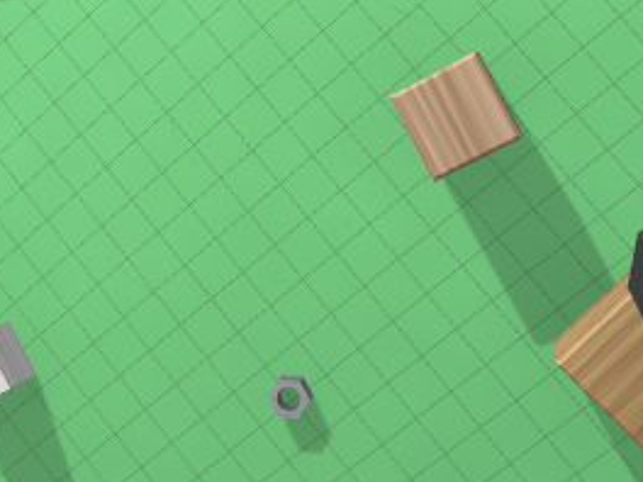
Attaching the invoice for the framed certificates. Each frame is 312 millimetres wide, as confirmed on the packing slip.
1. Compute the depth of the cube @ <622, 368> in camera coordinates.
Around 340 millimetres.
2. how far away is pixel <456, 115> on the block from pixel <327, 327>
Around 91 millimetres.
